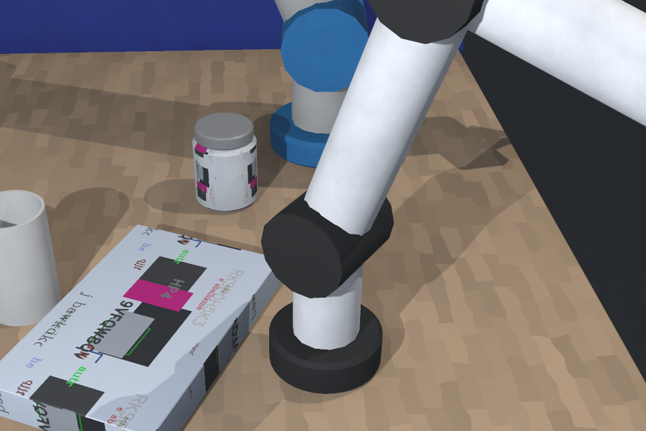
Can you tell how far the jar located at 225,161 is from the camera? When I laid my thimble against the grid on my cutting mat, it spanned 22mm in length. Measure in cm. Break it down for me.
True size ≈ 11.0 cm
Edges: (223, 112), (226, 211)
Size in the image = √((226 - 223)² + (211 - 112)²) = 99 px
Focal length ≈ 890 px
Distance = focal length × true size / size in the image = 890 × 11.0 / 99 = 98.9 cm
